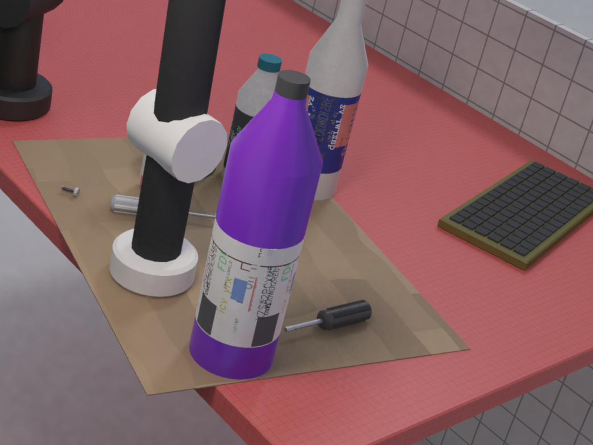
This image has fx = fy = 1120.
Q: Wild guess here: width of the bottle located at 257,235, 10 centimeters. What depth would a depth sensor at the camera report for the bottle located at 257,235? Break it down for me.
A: Real size: about 8.6 cm
Opposite edges: (215, 214), (305, 233)
Size in pixels = sqrt((305 - 215)^2 + (233 - 214)^2) = 92 px
Depth = focal length * real size / size in pixels = 1120 * 8.6 / 92 = 104.7 cm
